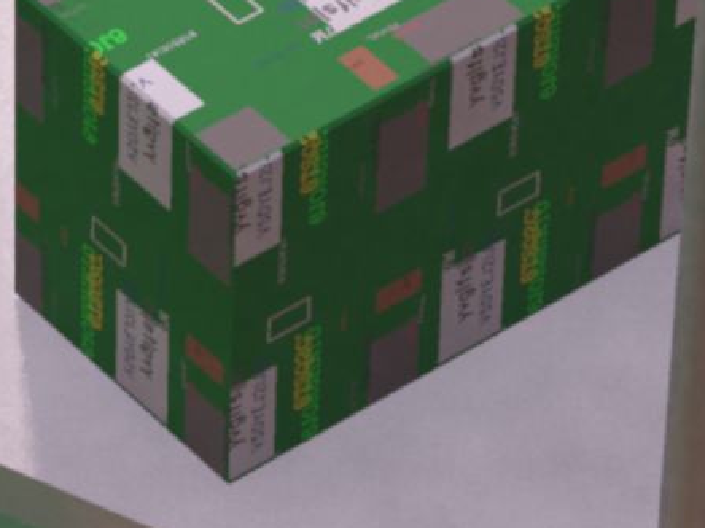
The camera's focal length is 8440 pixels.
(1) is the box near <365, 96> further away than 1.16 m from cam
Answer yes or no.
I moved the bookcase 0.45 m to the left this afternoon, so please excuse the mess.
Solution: yes
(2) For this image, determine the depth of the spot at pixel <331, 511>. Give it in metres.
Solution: around 1.47 m
